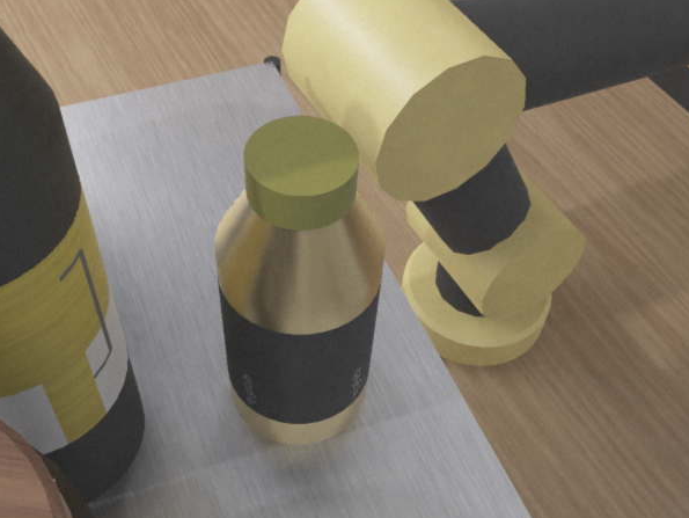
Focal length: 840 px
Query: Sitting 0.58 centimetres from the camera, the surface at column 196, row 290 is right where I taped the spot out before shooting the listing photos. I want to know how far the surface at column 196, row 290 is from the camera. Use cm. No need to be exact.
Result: It looks closer to 33 centimetres, so I'd double-check that 0.58 centimetres.
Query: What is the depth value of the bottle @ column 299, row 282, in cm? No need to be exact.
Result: roughly 23 centimetres
